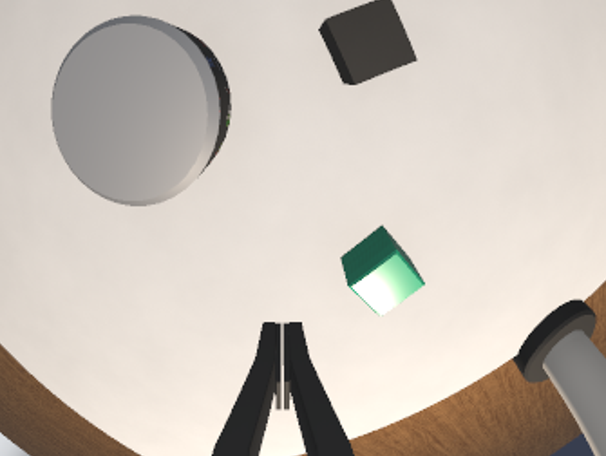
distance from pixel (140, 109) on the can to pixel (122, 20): 39 millimeters
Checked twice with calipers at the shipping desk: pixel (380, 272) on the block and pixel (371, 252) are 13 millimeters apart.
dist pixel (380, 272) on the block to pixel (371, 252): 13 millimeters
